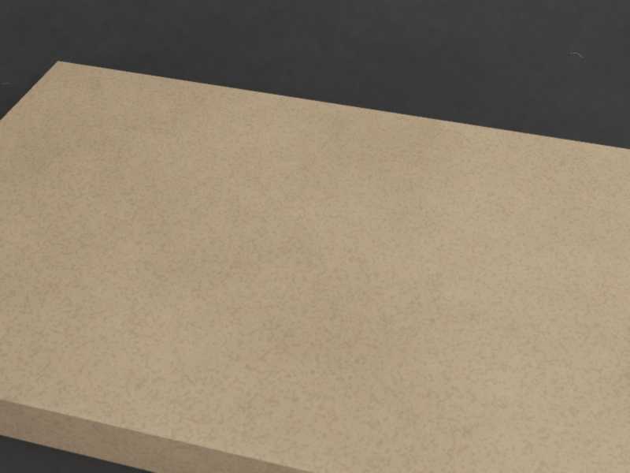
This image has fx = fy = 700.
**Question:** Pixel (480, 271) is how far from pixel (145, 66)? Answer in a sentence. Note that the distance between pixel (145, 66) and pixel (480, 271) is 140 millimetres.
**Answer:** It comes to 140 millimetres.

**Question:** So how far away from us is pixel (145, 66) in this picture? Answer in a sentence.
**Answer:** That's 233 millimetres.

